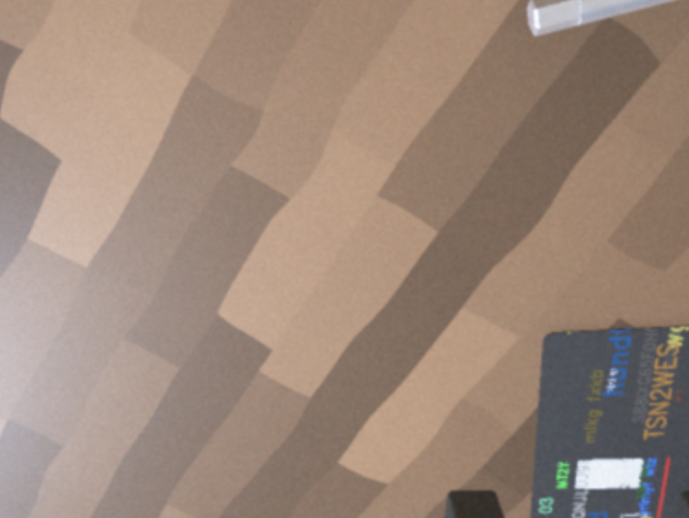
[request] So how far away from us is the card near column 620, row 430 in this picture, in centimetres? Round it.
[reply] 23 cm
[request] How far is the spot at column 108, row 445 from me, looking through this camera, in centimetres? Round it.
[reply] 23 cm
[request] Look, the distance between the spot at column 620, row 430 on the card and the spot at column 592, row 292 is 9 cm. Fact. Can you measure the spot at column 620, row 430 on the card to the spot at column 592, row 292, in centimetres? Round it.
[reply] 9 cm
